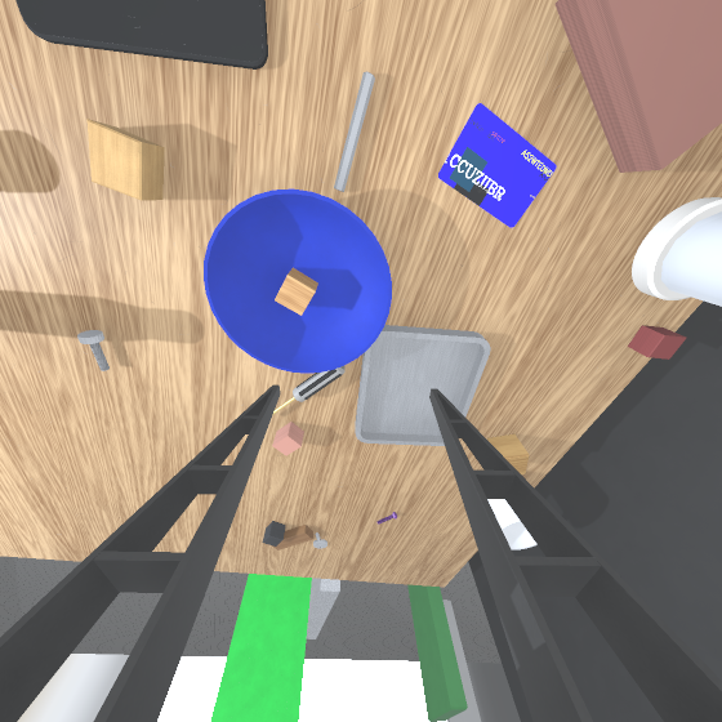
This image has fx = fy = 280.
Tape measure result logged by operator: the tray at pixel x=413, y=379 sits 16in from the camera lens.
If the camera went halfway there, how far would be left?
Going by the figure you gave, it's 8in.
